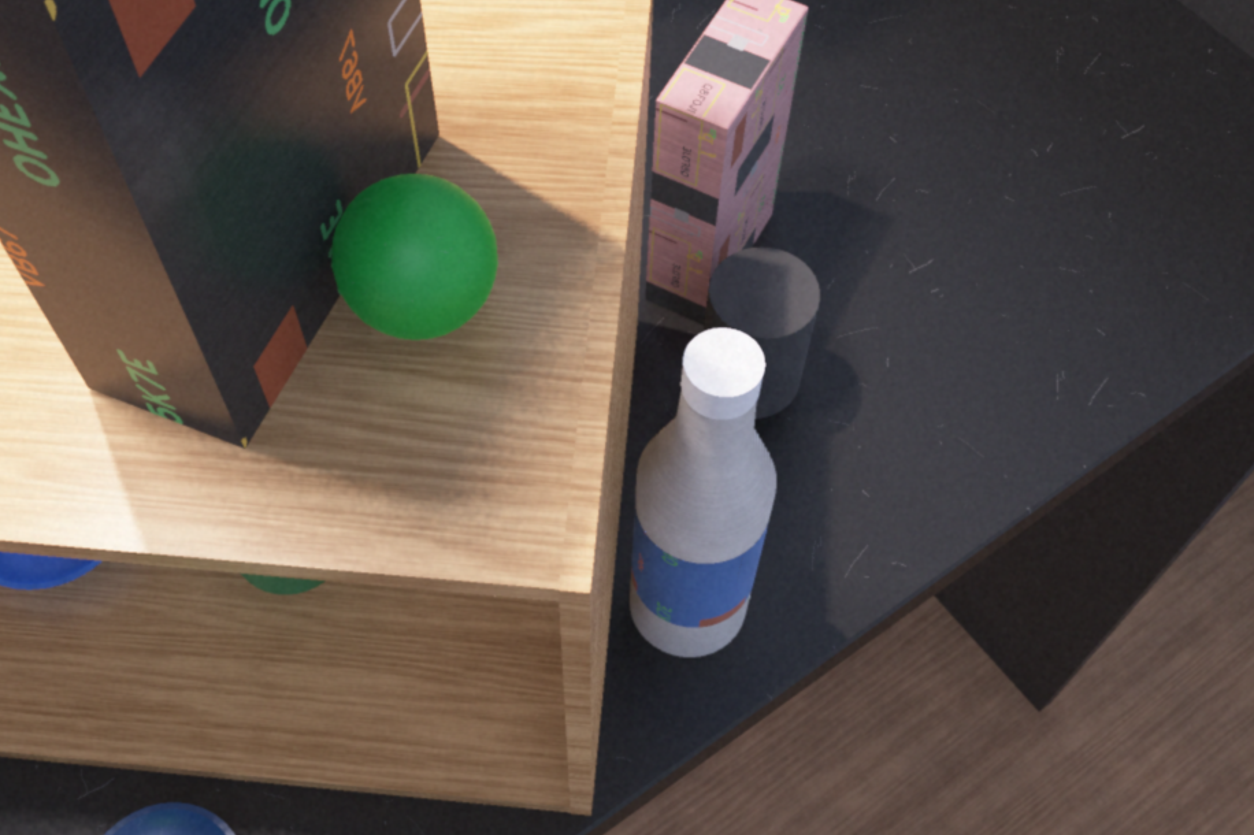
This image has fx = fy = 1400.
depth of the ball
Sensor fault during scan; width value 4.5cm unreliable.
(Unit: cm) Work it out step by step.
Physical size ≈ 5.3 cm
Opposite edges: (355, 197), (472, 314)
Size in pixels = √((472 − 355)² + (314 − 197)²) = 165 px
Depth = focal length × physical size / size in pixels = 1400 × 5.3 / 165 = 45.0 cm
